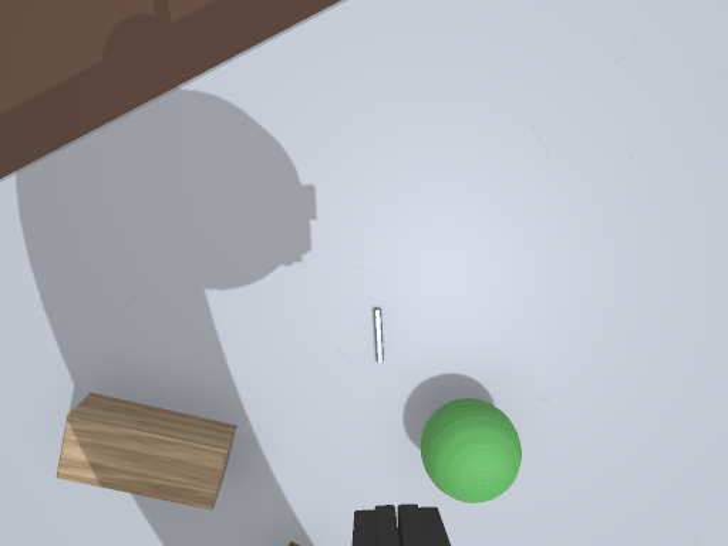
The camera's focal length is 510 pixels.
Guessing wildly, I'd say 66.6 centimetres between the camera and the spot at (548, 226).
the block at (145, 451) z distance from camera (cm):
28.2
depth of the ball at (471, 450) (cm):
26.7
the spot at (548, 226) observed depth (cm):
29.6
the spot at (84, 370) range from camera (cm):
30.1
